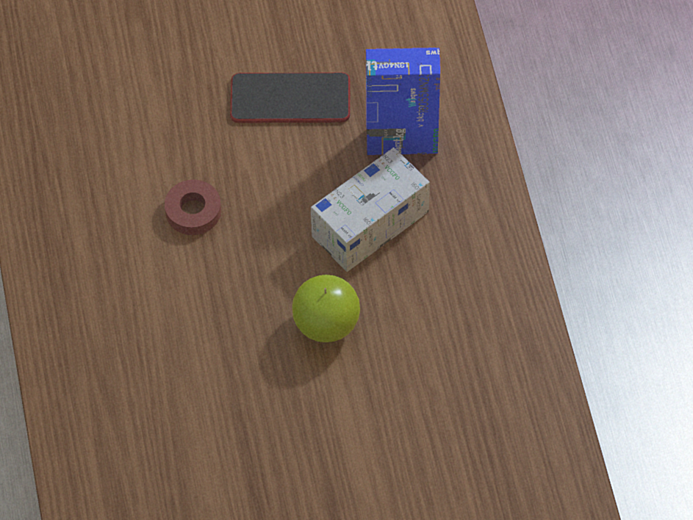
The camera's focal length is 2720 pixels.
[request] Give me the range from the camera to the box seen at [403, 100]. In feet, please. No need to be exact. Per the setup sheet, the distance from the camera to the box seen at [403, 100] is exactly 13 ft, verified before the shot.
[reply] 13 ft
